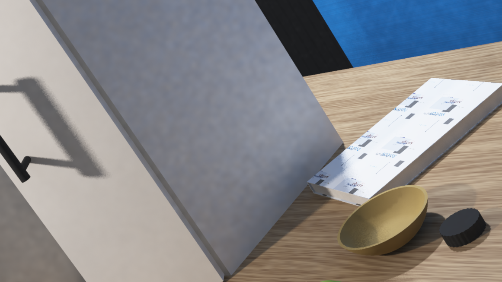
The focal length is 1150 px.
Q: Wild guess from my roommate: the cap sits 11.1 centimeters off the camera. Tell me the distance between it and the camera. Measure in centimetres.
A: 103
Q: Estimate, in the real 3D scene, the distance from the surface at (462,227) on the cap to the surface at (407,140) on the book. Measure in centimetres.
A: 22.8
